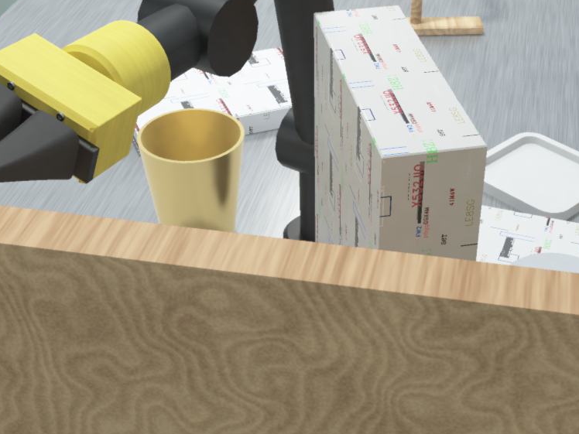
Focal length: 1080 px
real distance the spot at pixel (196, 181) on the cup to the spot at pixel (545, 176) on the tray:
354 mm
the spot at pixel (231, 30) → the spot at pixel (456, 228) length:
213 mm
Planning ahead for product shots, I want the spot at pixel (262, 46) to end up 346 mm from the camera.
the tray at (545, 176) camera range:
1033 mm
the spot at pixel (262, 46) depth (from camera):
1279 mm
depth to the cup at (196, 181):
882 mm
